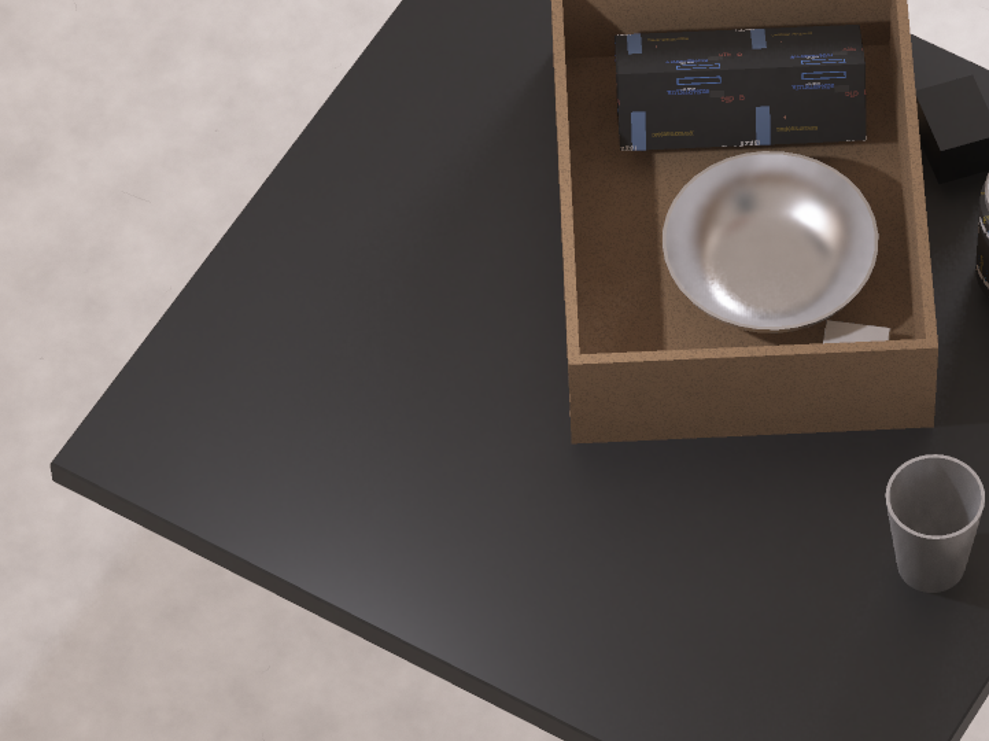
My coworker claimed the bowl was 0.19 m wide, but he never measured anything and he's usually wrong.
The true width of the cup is 0.07 m.
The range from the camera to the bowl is 4.92 m.
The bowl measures 0.18 m across.
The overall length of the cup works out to 0.11 m.
